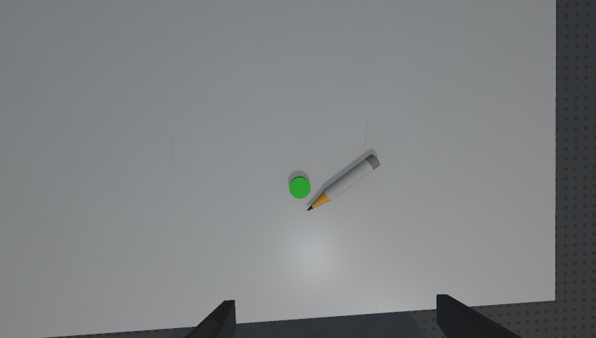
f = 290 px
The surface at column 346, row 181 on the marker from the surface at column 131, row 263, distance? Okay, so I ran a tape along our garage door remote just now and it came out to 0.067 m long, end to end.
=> 0.289 m
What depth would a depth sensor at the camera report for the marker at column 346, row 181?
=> 0.342 m
